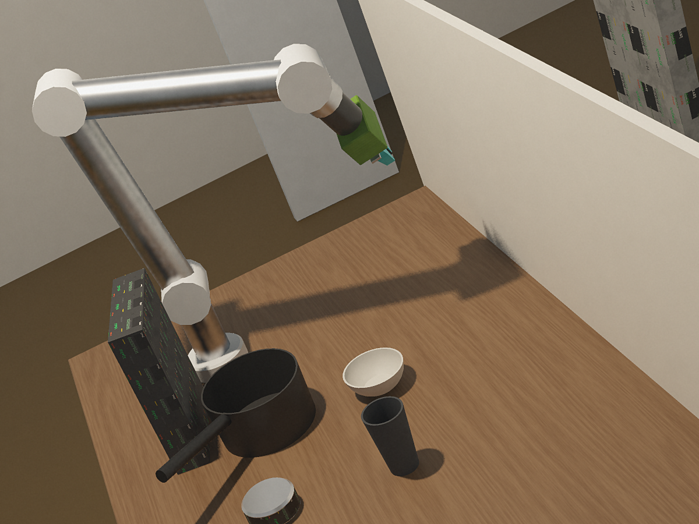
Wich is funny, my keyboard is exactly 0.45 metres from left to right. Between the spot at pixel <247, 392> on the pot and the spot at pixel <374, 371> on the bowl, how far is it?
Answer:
Roughly 0.23 metres
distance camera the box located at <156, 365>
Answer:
Roughly 2 metres
